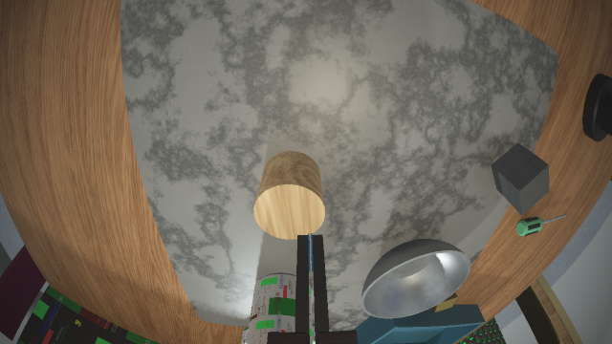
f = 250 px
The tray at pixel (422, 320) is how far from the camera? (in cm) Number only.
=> 28
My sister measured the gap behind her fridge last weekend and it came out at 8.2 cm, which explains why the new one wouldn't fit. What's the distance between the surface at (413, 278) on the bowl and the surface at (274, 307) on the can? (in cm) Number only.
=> 16.6
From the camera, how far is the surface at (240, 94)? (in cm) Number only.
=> 16
